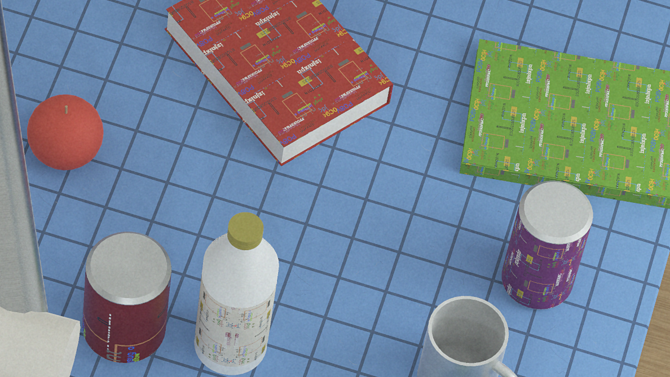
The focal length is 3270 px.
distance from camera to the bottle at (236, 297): 9.1 ft
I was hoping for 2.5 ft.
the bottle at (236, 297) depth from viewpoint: 9.1 ft
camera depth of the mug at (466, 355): 9.6 ft
